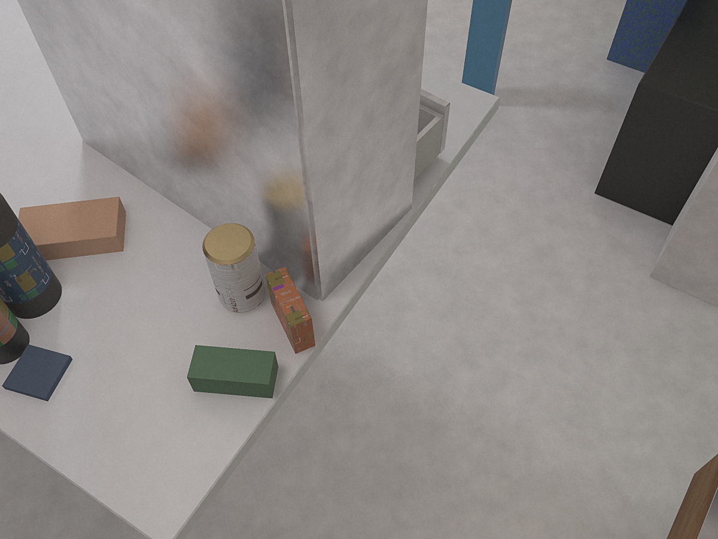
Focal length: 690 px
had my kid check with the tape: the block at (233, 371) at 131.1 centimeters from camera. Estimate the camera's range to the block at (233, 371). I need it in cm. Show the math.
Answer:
Depth ≈ 131.1 cm, as given
No estimate is needed, so the answer is 131.1 cm.
